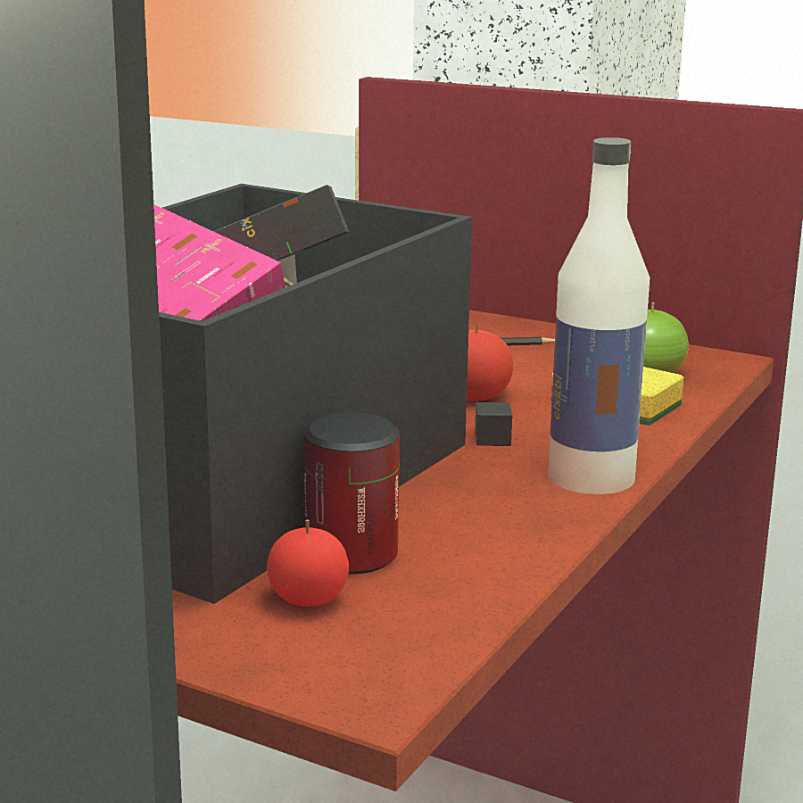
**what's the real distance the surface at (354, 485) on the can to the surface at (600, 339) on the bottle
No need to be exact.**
Approx. 27 centimeters.

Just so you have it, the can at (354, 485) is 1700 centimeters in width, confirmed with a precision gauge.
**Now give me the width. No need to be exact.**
I think there's been a mix-up: it looks like 7 centimeters, not 1700 centimeters.

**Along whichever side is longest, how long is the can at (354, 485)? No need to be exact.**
Approx. 13 centimeters.

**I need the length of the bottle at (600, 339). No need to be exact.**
Approx. 31 centimeters.

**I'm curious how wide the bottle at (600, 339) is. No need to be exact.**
Approx. 7 centimeters.

